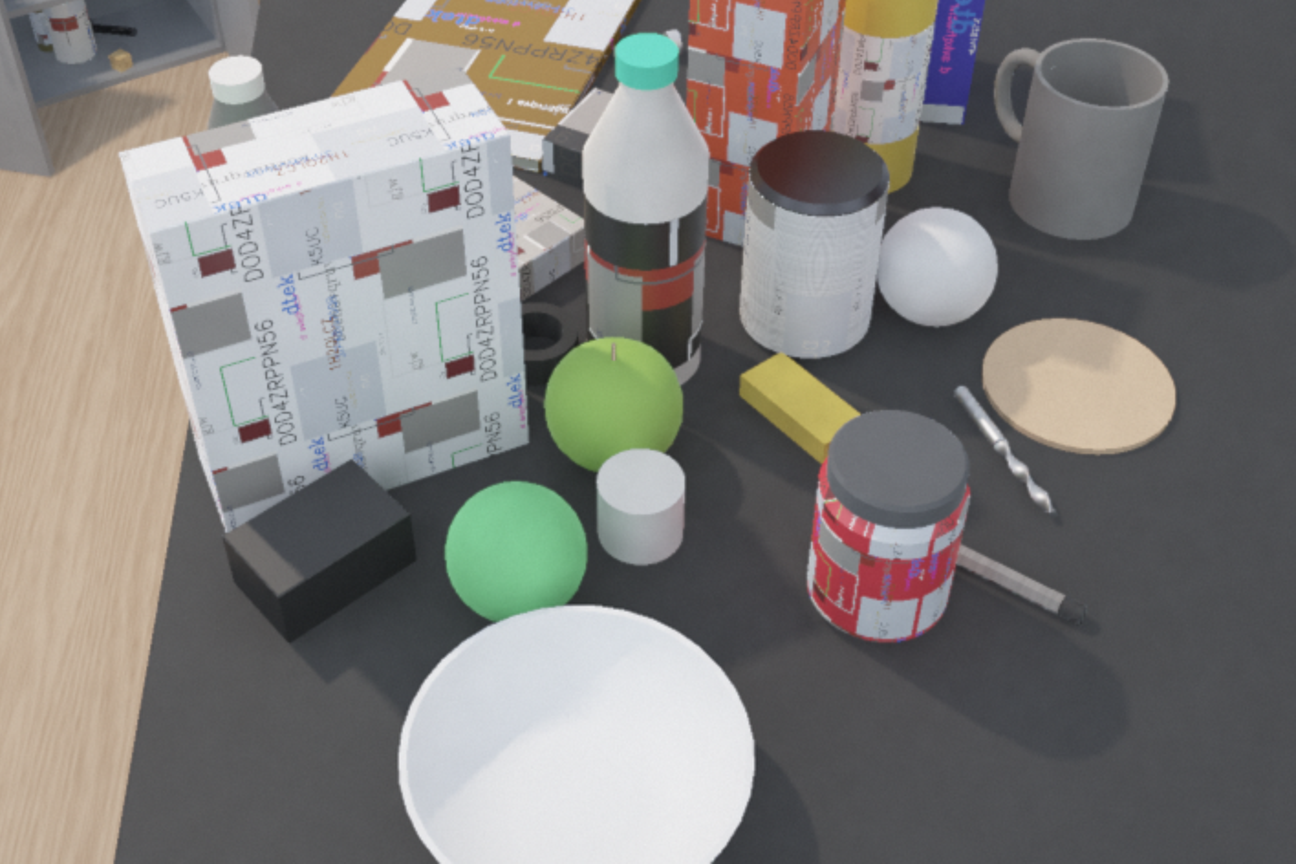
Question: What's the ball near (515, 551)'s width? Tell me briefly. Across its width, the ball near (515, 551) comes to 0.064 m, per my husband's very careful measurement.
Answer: 0.064 m wide.

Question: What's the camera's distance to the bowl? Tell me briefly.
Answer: It's 0.697 m away.

